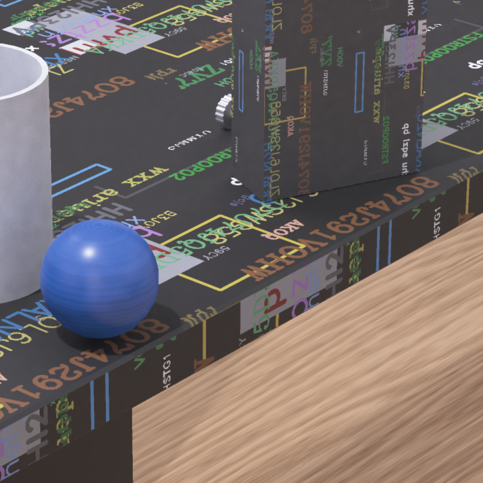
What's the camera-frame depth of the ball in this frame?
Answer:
4 feet
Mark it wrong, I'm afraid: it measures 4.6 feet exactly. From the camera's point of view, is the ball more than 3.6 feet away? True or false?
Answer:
True
